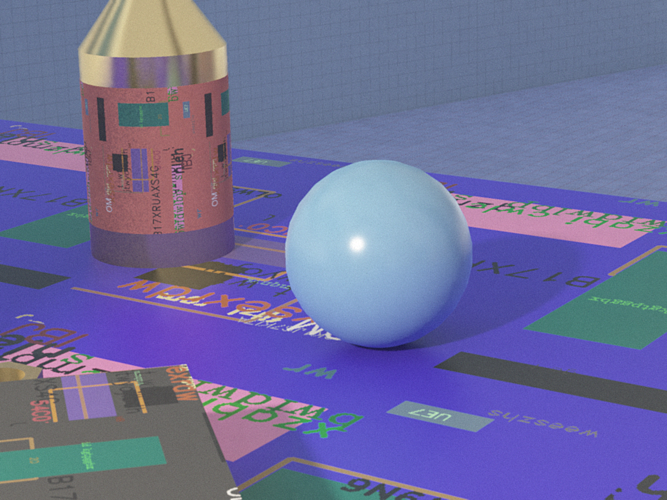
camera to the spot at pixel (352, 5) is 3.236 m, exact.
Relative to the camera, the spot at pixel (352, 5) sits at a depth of 3.236 m.
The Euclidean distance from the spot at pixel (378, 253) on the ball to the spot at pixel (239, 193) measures 0.211 m.
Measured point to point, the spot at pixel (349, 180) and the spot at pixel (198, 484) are 0.146 m apart.
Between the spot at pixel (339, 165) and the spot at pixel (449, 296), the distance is 0.242 m.
